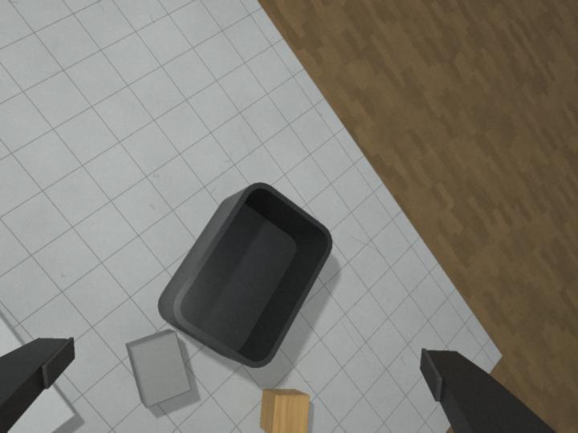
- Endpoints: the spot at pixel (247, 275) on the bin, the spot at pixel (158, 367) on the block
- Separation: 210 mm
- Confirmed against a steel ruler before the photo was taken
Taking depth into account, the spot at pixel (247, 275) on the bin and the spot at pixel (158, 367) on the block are 210 mm apart.
